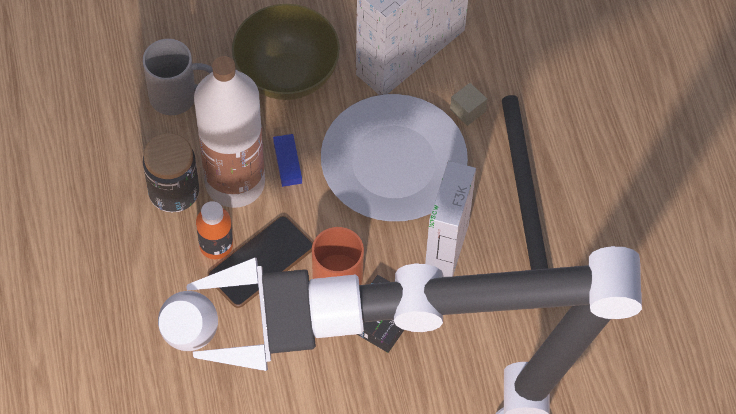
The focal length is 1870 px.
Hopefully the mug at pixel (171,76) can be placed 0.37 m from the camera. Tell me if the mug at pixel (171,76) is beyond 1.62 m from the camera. yes
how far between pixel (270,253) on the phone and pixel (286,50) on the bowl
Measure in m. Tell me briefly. Close to 0.35 m.
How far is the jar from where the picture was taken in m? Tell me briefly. It's 2.6 m away.
